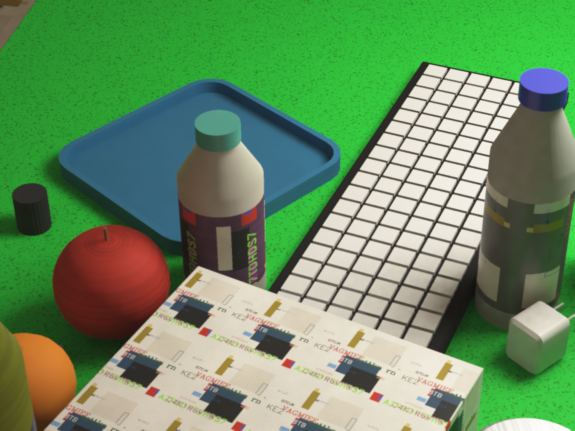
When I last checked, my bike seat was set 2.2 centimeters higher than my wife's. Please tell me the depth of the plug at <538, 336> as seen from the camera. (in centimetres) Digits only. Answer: 85.7
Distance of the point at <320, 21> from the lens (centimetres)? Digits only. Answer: 125
